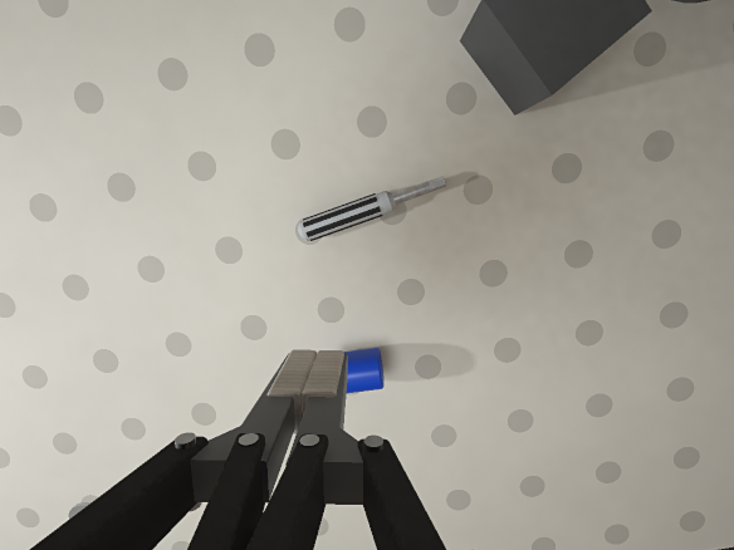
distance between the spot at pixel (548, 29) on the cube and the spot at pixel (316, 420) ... 20.1 cm
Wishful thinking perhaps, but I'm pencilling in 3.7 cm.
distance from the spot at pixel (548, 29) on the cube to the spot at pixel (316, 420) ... 20.1 cm
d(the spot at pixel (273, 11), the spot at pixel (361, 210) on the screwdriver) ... 13 cm
